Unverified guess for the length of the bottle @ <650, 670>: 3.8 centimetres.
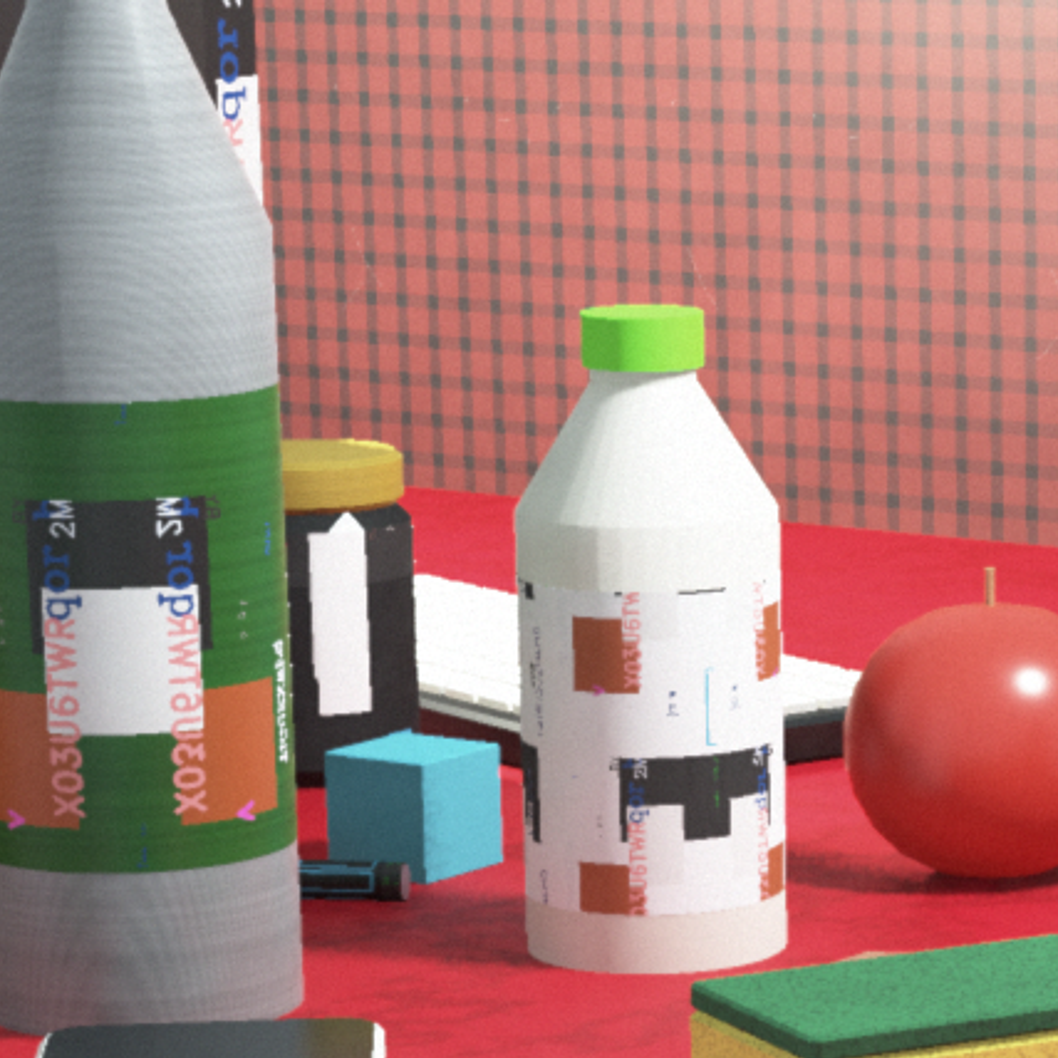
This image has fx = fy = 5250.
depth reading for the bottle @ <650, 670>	128.3 centimetres
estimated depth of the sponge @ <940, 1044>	114 centimetres
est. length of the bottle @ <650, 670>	16.4 centimetres
